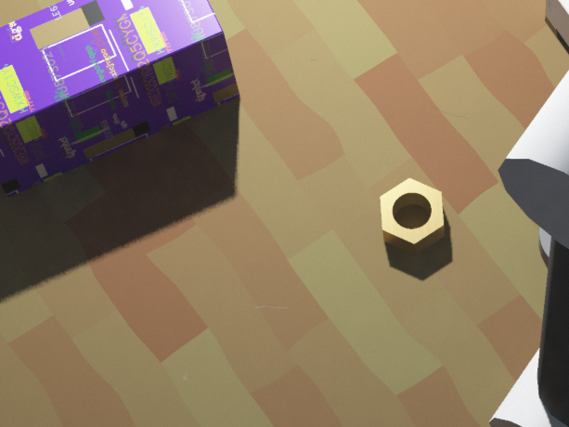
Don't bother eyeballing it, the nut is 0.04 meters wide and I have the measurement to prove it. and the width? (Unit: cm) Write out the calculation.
Real size = 4.0 cm (given)
Answer: 4.0 cm
